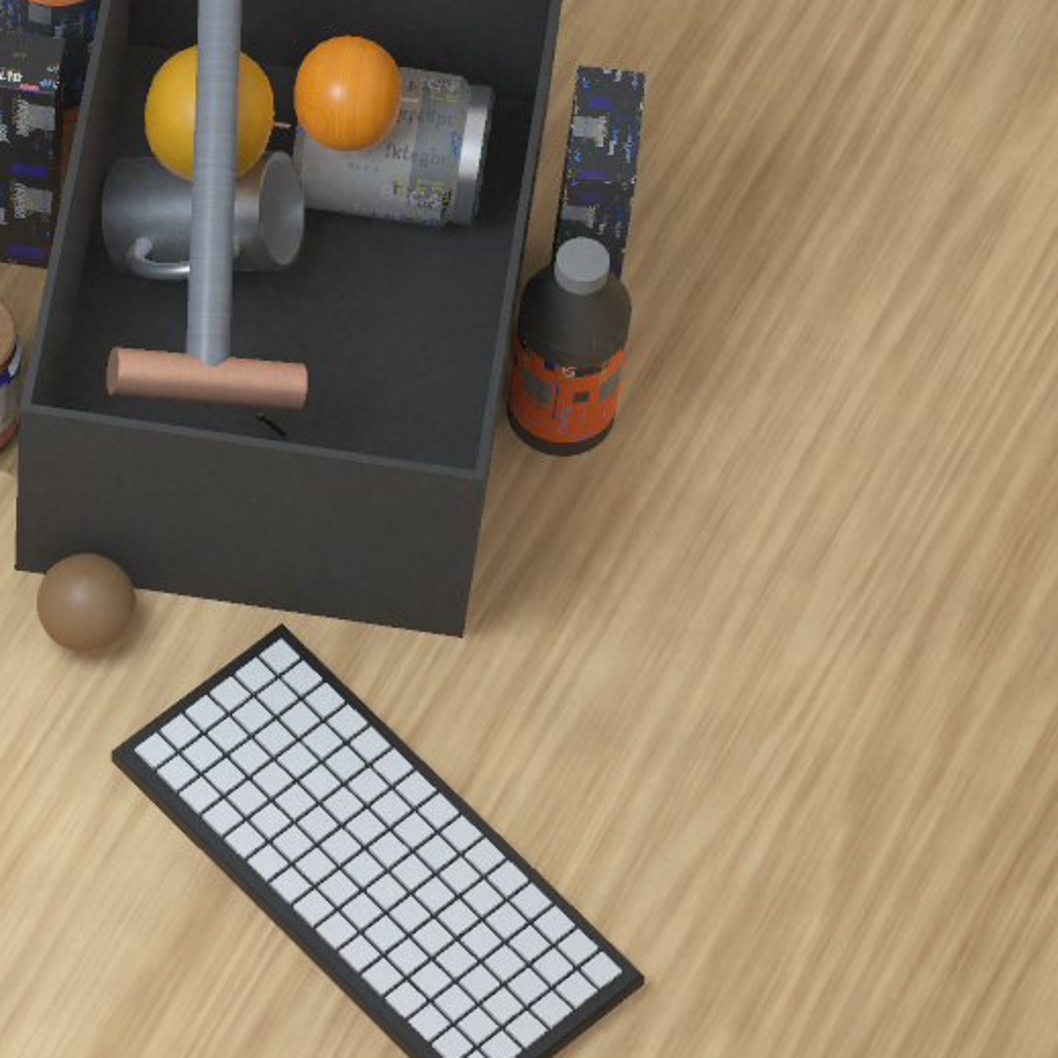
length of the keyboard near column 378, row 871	30 centimeters
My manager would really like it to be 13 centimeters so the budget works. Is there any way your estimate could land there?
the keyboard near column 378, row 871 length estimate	30 centimeters
